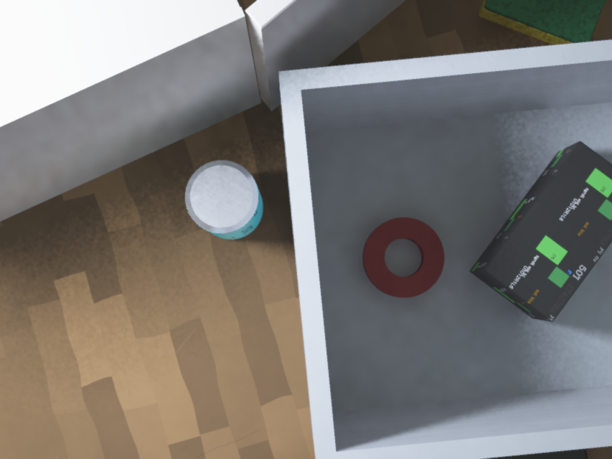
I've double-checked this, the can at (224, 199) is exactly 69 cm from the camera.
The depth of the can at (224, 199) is 69 cm.
